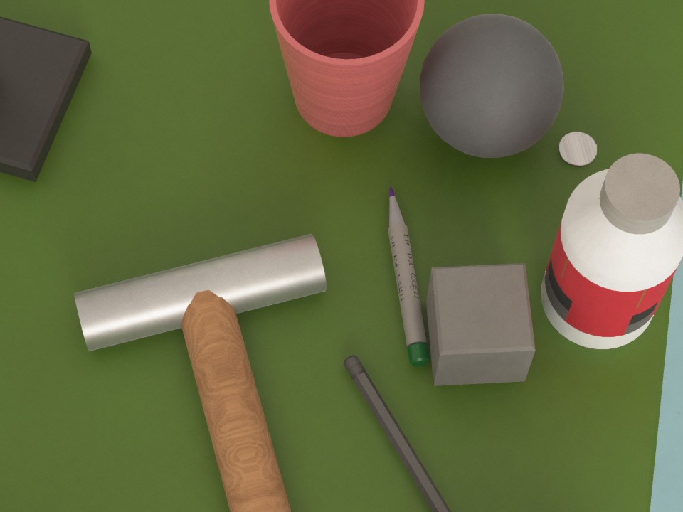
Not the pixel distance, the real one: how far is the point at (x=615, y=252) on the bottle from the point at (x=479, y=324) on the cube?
0.07m

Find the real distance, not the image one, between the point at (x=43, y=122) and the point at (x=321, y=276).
0.15m

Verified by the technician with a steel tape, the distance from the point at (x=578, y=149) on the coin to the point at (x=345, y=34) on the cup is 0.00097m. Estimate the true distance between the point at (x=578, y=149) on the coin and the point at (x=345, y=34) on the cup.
It looks closer to 0.12m, so I'd double-check that 0.00097m.

